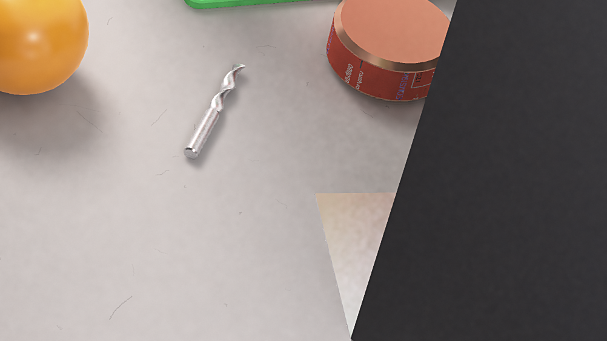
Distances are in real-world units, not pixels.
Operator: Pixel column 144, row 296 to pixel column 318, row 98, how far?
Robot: 21.3 cm
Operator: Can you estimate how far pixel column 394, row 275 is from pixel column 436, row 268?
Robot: 3.5 cm
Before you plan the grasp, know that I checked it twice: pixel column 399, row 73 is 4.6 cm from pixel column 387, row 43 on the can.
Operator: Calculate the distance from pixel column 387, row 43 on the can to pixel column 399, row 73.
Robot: 4.6 cm
